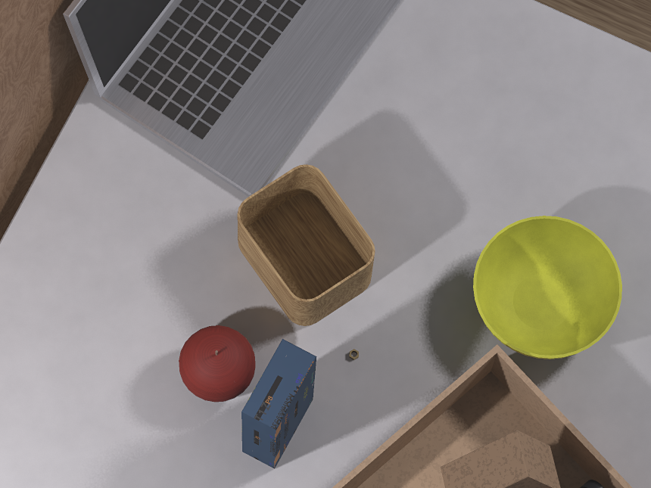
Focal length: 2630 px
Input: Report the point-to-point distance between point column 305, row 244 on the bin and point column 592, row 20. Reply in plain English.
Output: The distance is about 96 cm.
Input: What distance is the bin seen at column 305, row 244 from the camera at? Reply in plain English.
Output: It's 280 cm away.
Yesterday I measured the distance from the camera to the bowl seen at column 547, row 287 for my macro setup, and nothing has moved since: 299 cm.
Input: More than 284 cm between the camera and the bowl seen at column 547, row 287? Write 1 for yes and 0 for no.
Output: 1
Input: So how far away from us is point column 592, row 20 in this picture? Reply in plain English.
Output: It's 388 cm away.
